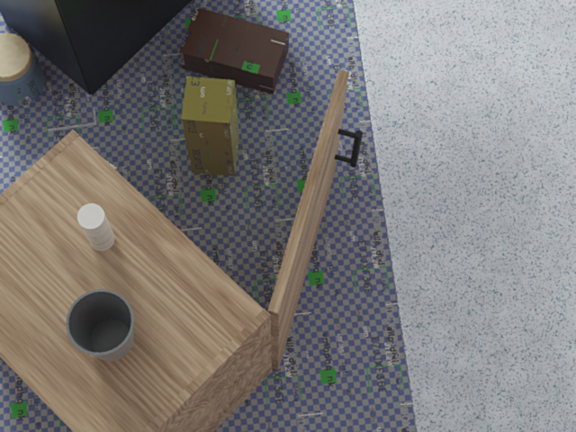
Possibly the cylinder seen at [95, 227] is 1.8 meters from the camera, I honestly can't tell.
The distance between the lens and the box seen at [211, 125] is 1.59 meters.
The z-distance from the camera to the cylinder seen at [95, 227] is 1.28 meters.
